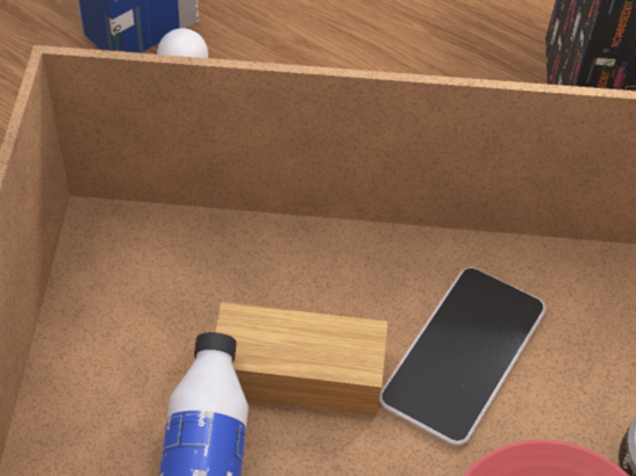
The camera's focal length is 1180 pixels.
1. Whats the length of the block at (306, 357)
10.9 centimeters
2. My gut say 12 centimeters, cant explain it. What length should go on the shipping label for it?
10.9 centimeters
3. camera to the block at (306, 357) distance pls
87.4 centimeters
